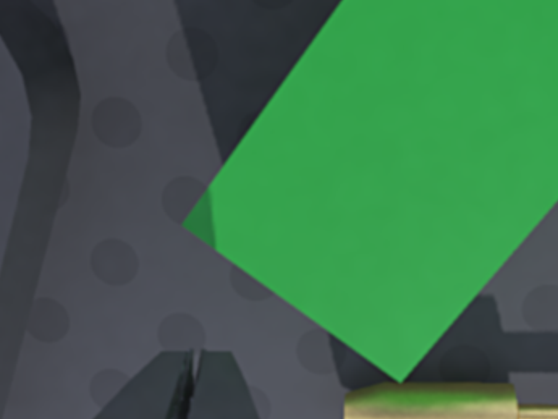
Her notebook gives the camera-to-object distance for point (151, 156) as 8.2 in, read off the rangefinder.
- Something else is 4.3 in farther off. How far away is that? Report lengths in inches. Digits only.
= 12.5
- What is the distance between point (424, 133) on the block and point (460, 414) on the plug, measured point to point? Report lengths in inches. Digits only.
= 3
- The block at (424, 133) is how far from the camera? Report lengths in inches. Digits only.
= 6.2
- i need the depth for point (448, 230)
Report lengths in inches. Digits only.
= 6.3
